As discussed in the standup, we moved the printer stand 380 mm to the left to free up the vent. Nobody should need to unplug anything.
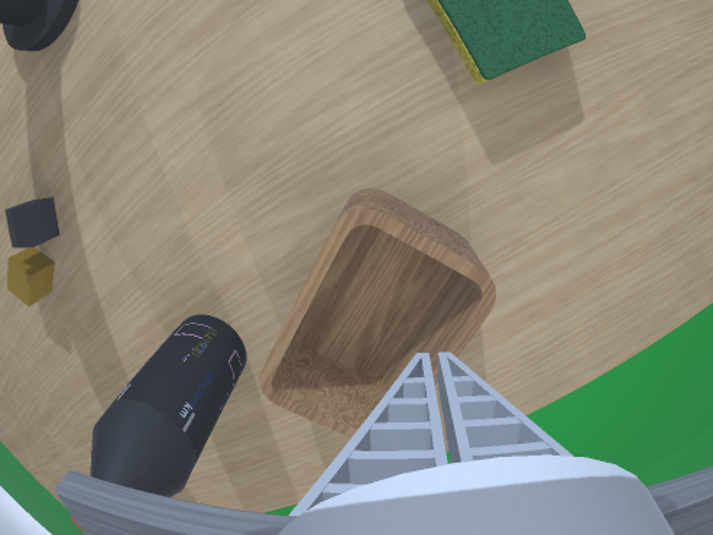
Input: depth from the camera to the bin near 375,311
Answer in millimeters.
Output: 276
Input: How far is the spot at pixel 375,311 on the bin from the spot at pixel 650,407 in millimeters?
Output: 1818
